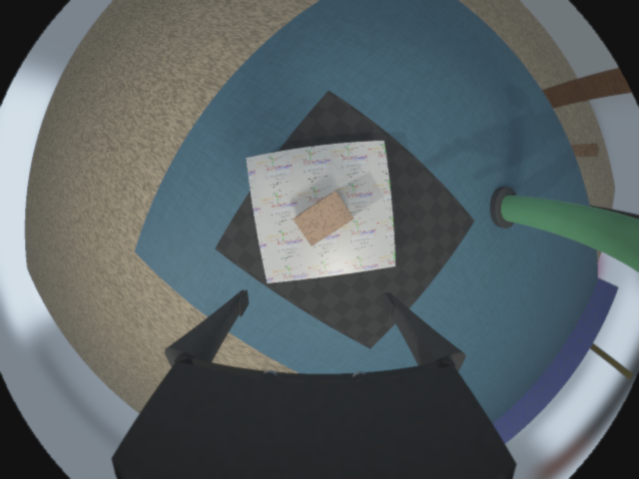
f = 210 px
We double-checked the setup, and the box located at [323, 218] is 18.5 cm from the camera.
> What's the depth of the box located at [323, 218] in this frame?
18.5 cm
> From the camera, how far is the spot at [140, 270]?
96.3 cm
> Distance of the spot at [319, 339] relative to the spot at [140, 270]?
126.5 cm
